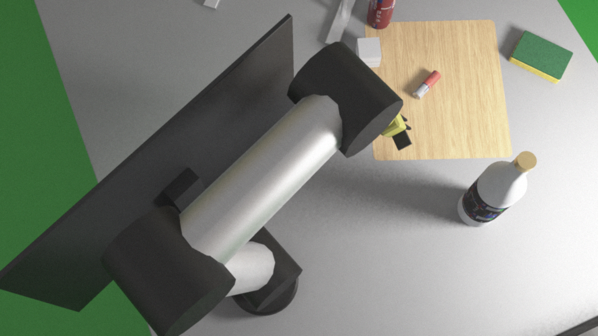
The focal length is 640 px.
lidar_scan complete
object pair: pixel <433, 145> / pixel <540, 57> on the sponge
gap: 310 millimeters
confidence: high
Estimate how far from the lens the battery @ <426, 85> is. The battery @ <426, 85> has a depth from the camera of 1375 millimeters.
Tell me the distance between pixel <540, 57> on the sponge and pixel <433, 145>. Measured point to point, pixel <540, 57> on the sponge and pixel <433, 145> are 310 millimeters apart.
